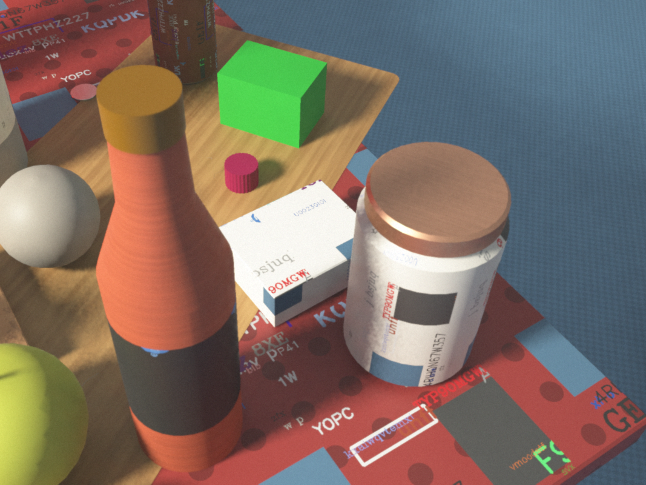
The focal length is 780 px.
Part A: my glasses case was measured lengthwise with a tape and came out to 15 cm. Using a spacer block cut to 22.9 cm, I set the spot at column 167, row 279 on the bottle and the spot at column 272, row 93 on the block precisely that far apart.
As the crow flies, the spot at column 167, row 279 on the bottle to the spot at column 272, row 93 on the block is 22.9 cm.
